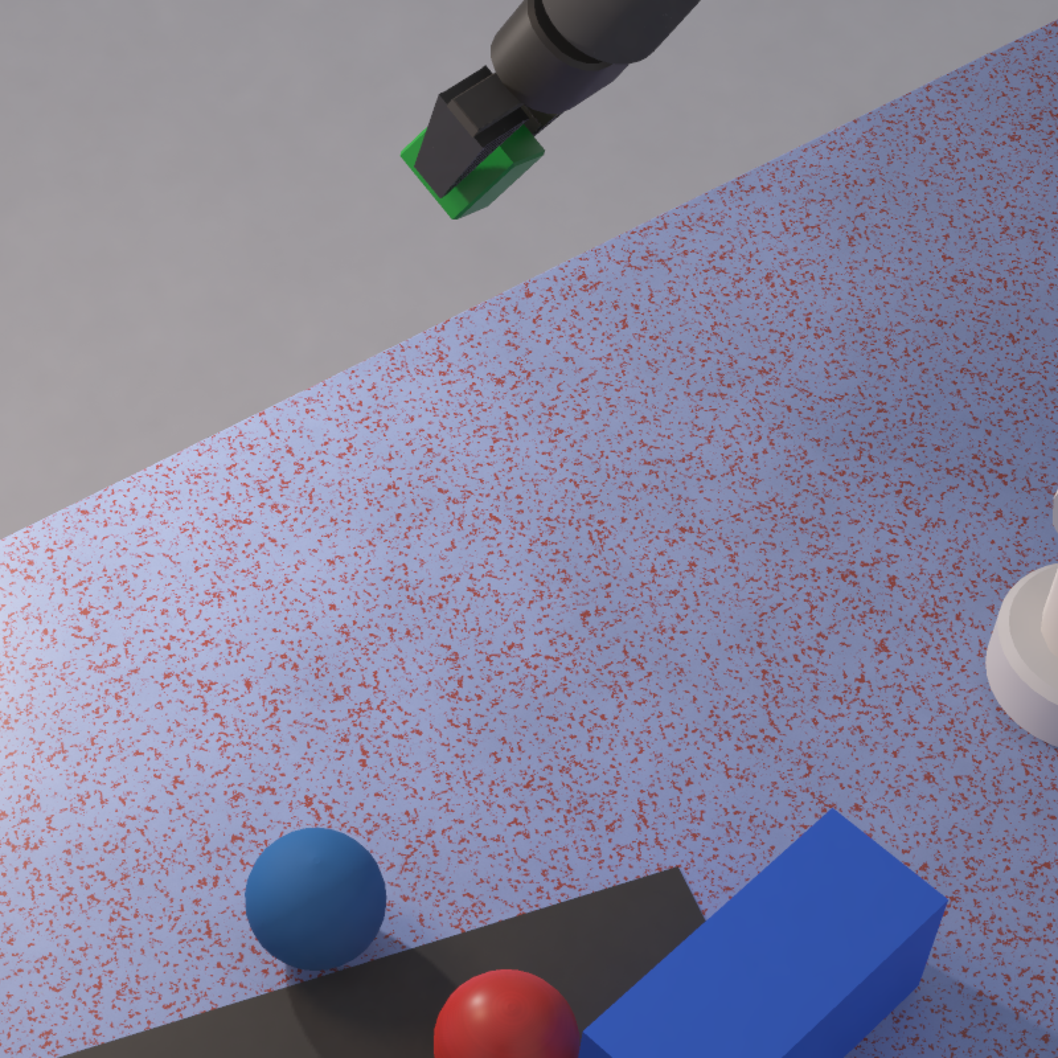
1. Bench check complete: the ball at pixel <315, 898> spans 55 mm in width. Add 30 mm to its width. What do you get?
85 mm
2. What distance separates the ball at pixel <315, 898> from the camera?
about 1106 mm
